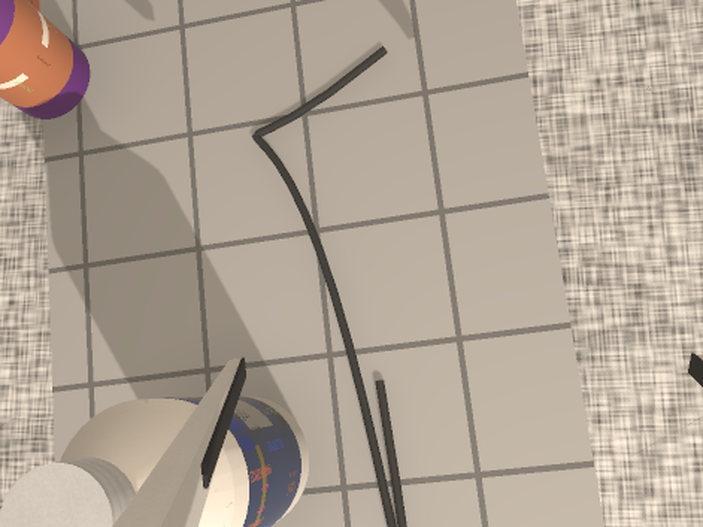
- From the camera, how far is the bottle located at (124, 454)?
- about 0.174 m
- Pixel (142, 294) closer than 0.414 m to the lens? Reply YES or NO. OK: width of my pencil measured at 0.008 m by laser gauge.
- YES
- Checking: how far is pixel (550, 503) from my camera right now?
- about 0.265 m
